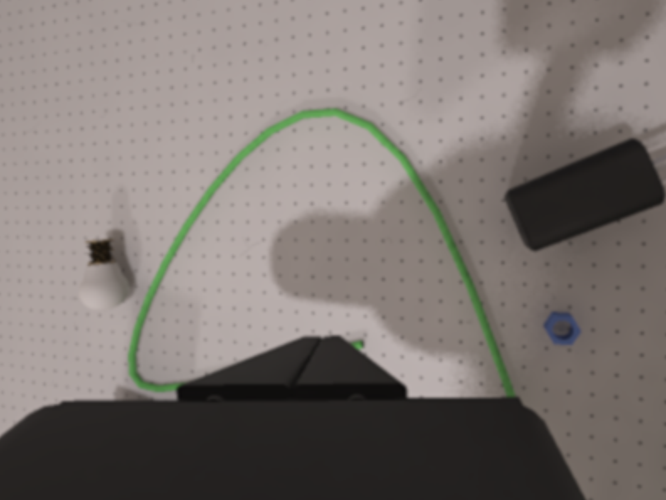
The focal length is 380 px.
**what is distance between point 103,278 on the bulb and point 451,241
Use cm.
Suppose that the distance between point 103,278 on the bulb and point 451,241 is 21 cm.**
21 cm

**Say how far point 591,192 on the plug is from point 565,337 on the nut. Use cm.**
about 8 cm

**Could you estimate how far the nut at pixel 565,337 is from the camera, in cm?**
about 17 cm

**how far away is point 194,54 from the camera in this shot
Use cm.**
about 24 cm

